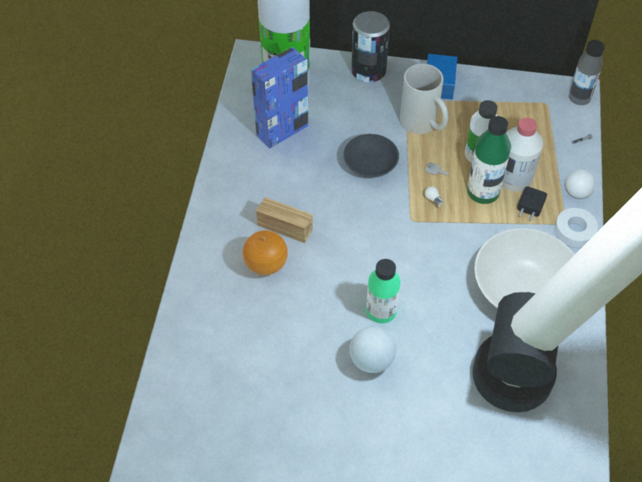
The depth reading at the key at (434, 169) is 166 cm.
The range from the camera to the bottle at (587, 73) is 169 cm.
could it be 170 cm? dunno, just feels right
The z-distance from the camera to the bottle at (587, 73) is 169 cm.
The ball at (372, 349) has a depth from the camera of 139 cm.
